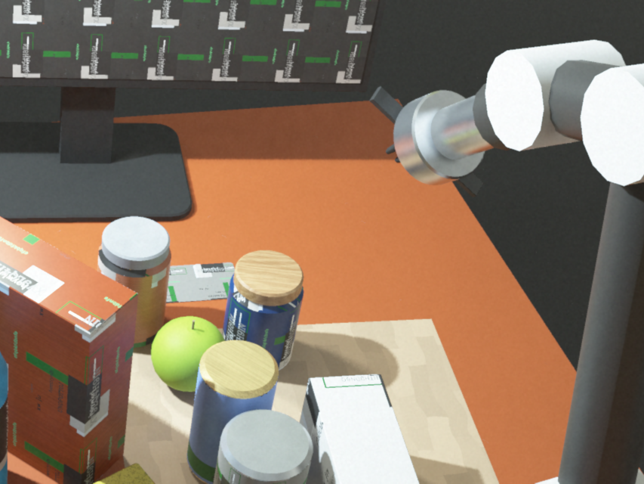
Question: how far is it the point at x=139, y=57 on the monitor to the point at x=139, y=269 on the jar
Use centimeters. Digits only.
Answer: 27.6

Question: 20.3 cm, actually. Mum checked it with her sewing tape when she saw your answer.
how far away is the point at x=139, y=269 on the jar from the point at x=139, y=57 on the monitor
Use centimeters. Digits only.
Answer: 20.3

